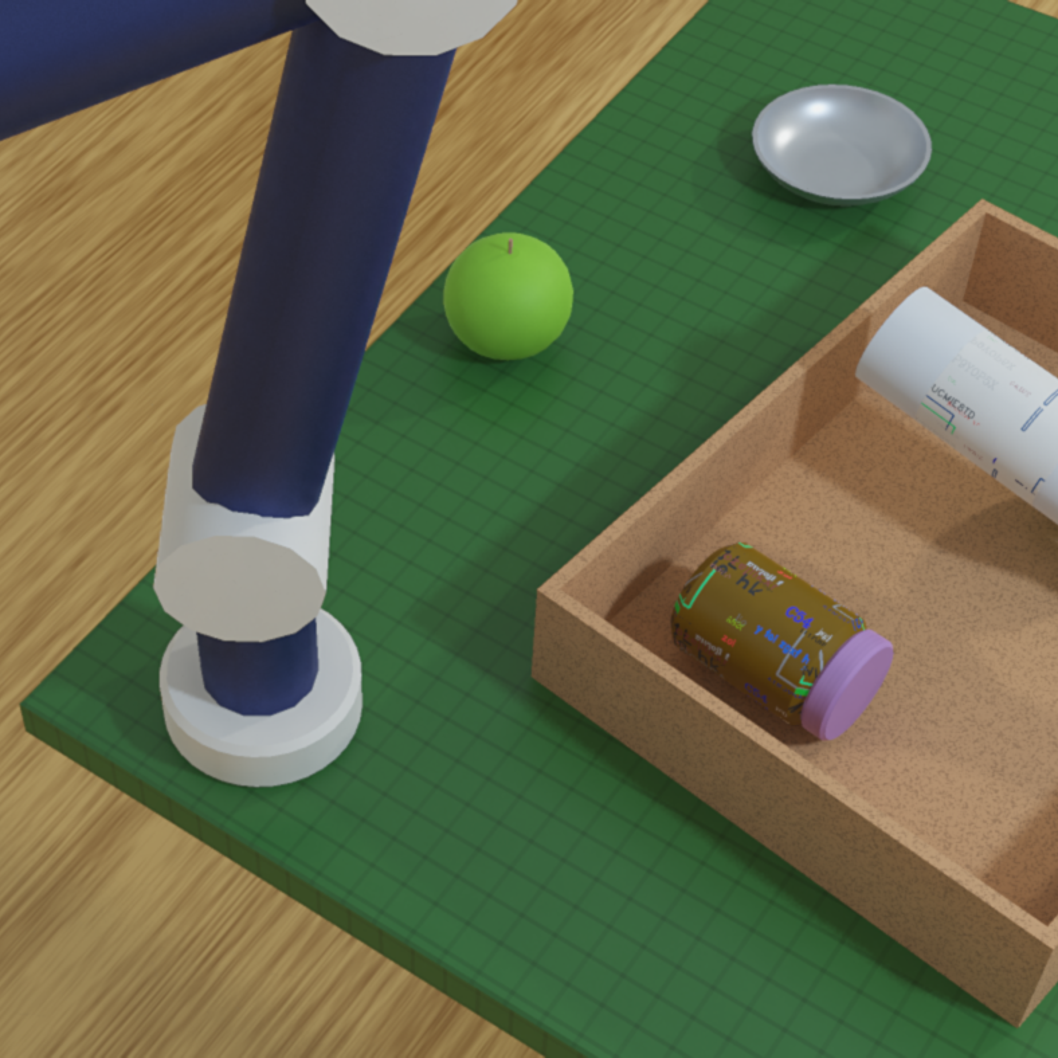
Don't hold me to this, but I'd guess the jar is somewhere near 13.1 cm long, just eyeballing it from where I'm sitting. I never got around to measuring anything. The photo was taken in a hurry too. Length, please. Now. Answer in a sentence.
I'd put the jar at 10.9 cm.
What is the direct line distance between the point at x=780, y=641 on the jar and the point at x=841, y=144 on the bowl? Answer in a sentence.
It comes to 46.6 cm.
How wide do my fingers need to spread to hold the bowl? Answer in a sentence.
That'd be about 11.1 cm.
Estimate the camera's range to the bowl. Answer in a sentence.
Its depth is about 143 cm.
